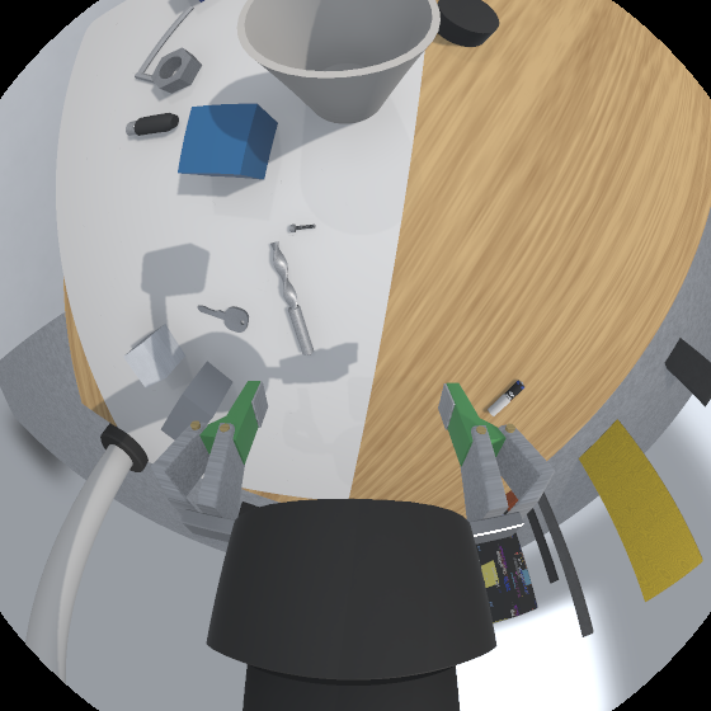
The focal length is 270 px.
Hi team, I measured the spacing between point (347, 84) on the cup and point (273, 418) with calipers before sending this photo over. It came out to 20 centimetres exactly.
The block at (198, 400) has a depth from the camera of 15 centimetres.
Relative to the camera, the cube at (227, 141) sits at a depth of 8 centimetres.
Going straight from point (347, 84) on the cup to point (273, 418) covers 20 centimetres.
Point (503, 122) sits 9 centimetres from the camera.
